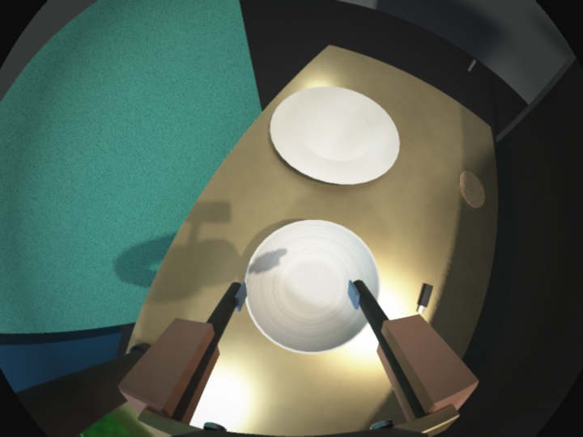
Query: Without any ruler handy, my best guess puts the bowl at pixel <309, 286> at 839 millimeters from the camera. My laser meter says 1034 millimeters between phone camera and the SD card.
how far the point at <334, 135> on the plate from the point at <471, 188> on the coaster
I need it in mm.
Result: 331
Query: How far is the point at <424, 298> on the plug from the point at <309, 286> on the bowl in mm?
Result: 195
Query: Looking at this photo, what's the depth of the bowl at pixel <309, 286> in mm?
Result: 287
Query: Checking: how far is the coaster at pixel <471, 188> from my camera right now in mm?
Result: 322
